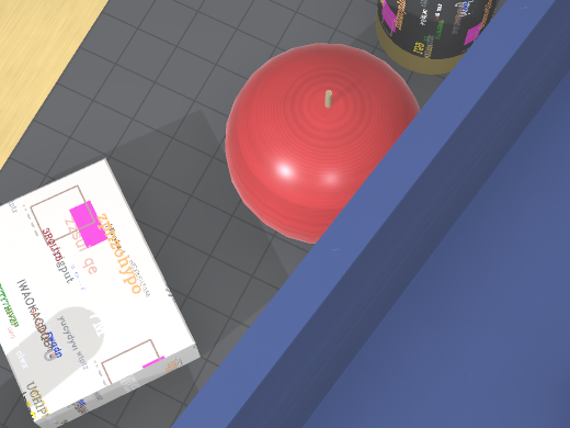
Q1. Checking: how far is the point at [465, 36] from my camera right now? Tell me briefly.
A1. The point at [465, 36] has a depth from the camera of 49.3cm.

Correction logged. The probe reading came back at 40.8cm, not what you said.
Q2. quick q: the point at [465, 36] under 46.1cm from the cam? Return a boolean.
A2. true

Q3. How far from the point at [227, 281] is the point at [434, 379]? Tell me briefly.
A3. A string stretched from the point at [434, 379] to the point at [227, 281] would measure 7.9cm.

